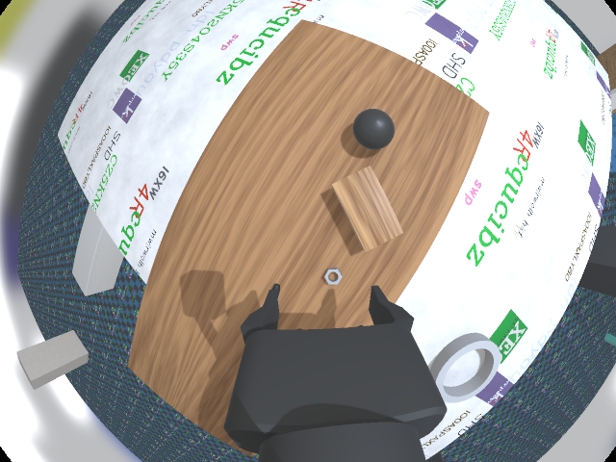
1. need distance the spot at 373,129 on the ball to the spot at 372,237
0.101 m
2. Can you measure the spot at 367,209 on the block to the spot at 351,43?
0.224 m
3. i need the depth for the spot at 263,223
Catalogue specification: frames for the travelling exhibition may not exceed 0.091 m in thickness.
0.254 m
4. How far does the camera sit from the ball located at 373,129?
0.195 m
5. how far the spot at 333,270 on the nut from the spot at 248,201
0.12 m
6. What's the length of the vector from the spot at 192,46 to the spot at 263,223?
0.324 m
